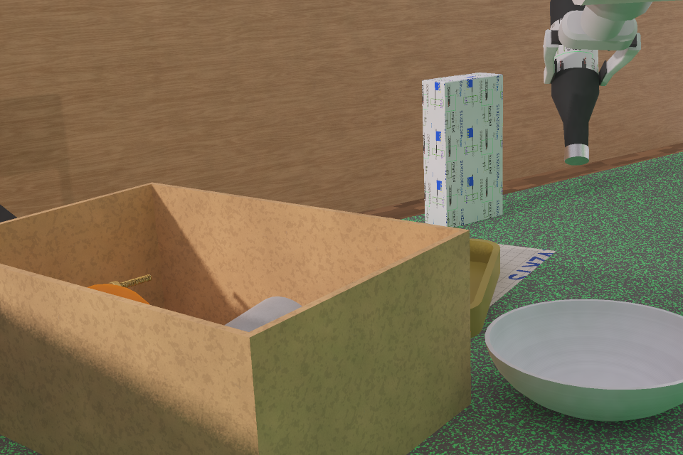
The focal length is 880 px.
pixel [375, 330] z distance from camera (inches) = 19
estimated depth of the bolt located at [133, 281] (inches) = 25.3
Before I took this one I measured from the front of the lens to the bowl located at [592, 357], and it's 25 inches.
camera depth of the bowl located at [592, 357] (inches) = 25
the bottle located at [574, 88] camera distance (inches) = 44.4
